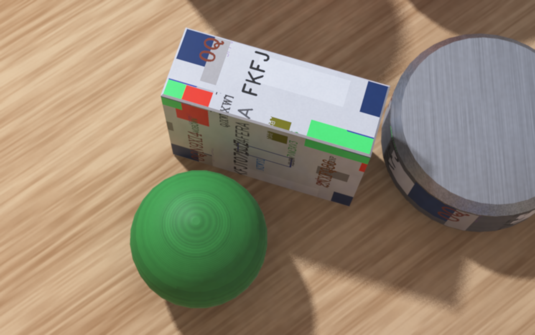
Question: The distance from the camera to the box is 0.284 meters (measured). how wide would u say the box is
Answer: Approx. 0.07 meters.

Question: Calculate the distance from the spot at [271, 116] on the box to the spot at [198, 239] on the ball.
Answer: Approx. 0.046 meters.

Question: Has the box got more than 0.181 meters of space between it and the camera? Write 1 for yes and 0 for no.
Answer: 1

